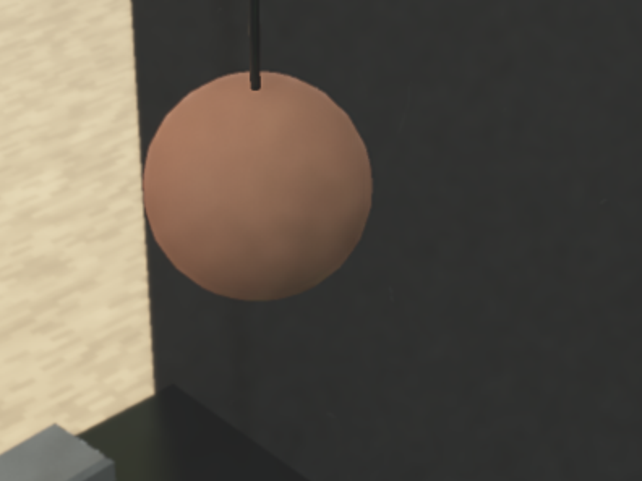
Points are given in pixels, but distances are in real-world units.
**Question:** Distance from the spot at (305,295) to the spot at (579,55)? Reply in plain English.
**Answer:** About 15.3 cm apart.

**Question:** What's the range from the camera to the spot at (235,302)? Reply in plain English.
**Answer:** 57.3 cm from the camera.

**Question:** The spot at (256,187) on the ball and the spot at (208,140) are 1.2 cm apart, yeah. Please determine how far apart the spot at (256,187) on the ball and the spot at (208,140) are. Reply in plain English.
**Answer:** 1.2 cm

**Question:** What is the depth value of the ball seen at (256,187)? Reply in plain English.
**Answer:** Depth: 29.5 cm.

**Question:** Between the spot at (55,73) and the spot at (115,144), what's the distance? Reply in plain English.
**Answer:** 19.4 cm

